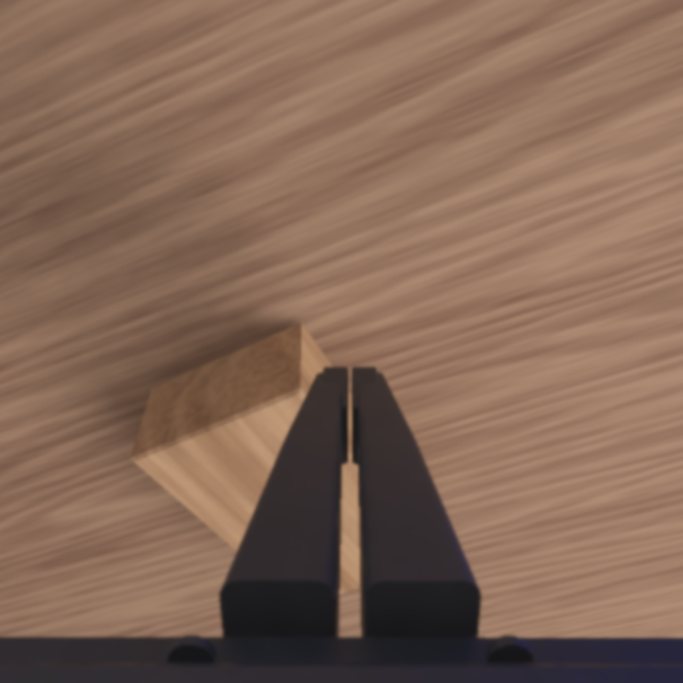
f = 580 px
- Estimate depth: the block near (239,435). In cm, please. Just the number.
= 18
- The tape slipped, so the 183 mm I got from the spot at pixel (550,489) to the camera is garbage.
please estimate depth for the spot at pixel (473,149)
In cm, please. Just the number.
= 16.1
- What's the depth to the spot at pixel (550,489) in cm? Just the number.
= 26
